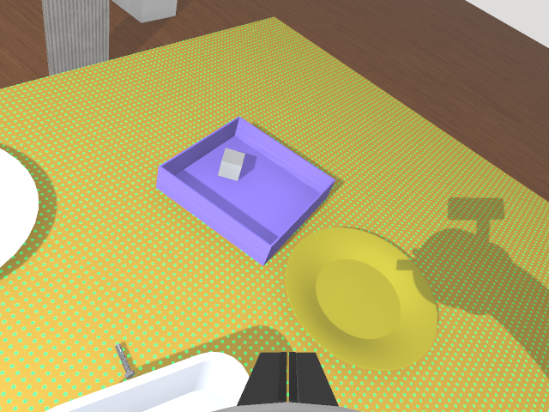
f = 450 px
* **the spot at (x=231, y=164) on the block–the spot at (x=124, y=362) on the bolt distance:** 0.277 metres
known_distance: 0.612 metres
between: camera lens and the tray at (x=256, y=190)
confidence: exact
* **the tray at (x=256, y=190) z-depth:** 0.612 metres
